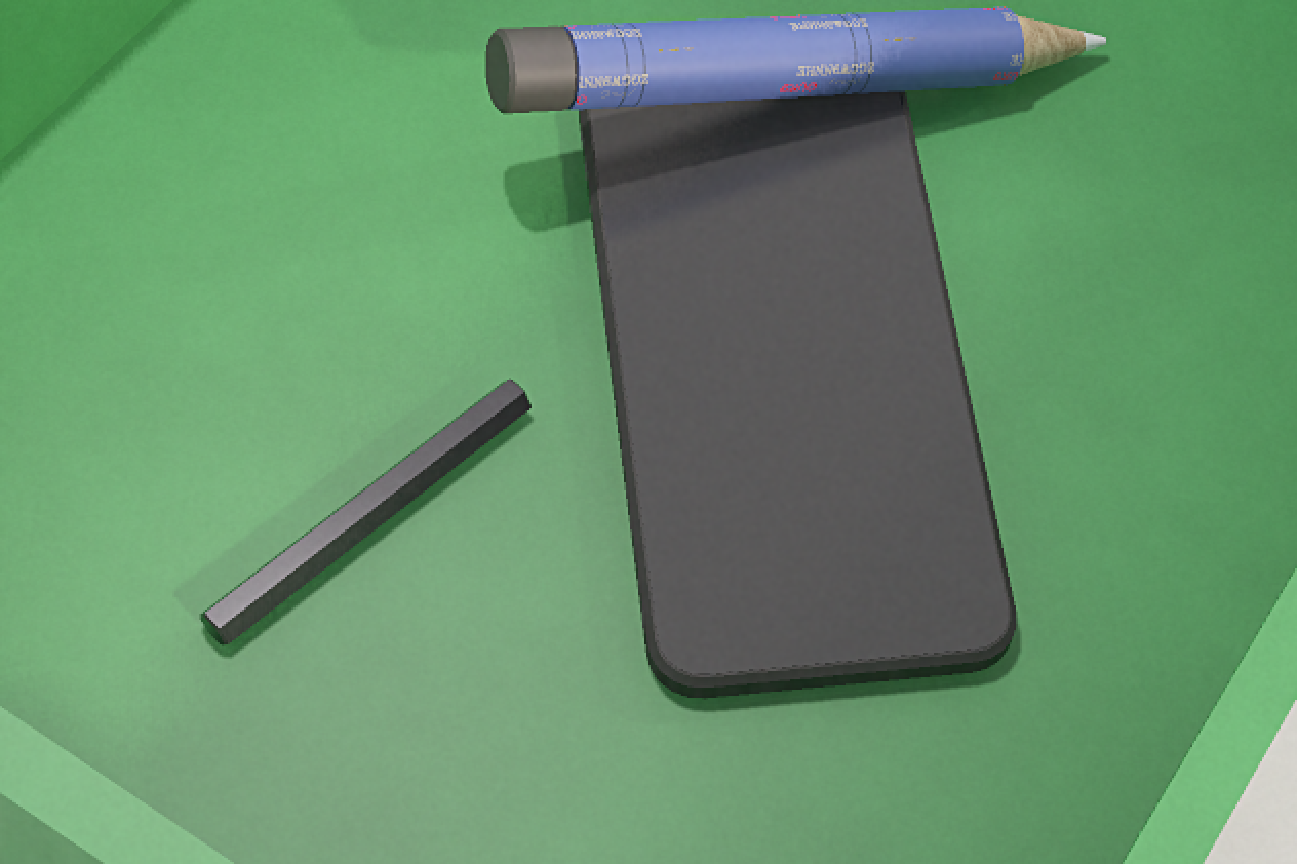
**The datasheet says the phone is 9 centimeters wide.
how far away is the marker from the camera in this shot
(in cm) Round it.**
approx. 63 centimeters

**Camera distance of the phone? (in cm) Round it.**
approx. 61 centimeters

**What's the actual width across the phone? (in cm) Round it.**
9 centimeters

